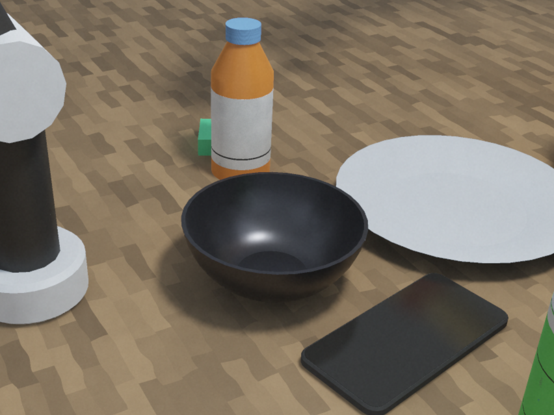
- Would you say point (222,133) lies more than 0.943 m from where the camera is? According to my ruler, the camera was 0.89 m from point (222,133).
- No.
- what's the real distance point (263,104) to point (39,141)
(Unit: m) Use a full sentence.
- The Euclidean distance from point (263,104) to point (39,141) measures 0.295 m.
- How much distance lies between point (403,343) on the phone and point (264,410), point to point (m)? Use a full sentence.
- The vector from point (403,343) on the phone to point (264,410) has a length of 0.136 m.
